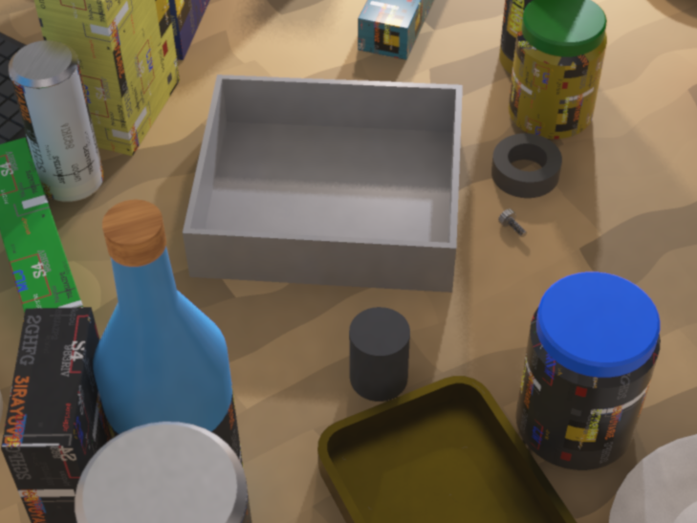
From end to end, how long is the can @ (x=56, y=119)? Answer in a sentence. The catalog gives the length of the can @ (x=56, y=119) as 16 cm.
The overall length of the can @ (x=56, y=119) works out to 16 cm.

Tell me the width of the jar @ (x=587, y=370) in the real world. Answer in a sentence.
The width across the jar @ (x=587, y=370) works out to 9.2 cm.

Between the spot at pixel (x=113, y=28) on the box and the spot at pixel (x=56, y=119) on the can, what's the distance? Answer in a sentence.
Measured in 3D, the distance from the spot at pixel (x=113, y=28) on the box to the spot at pixel (x=56, y=119) on the can is 9.8 cm.

